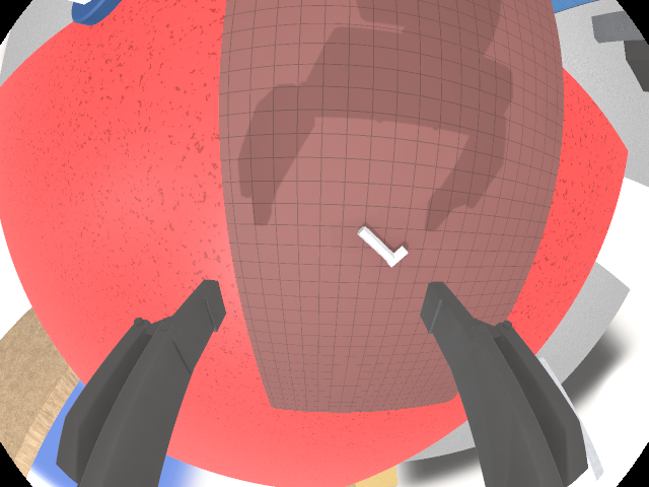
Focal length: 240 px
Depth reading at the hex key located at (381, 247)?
15.6 cm.

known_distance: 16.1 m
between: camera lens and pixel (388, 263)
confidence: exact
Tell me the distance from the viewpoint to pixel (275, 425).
31.1 cm.

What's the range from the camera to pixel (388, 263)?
I think there's been a mix-up: it looks like 16.1 cm, not 16.1 m.

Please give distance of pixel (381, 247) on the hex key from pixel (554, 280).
22.8 cm.

